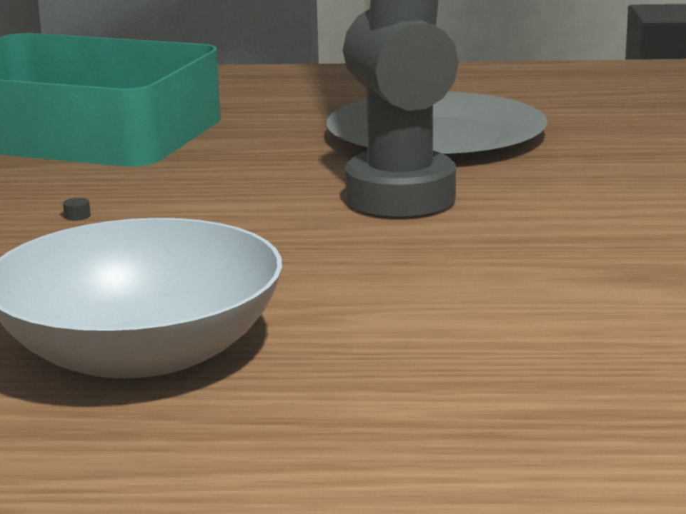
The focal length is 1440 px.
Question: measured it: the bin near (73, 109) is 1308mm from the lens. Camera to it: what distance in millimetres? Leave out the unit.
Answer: 1308

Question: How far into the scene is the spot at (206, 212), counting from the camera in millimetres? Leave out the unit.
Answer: 1192

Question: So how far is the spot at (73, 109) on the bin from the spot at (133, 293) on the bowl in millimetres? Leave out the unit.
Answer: 361

